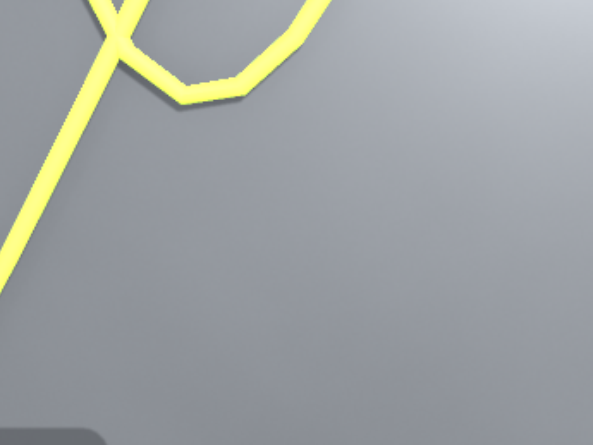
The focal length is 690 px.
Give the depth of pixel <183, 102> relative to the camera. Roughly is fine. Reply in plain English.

Somewhere near 11cm.

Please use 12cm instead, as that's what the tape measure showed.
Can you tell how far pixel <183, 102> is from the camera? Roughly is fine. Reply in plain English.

That's given as 12cm.

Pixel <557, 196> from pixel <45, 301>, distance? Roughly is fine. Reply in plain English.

10cm

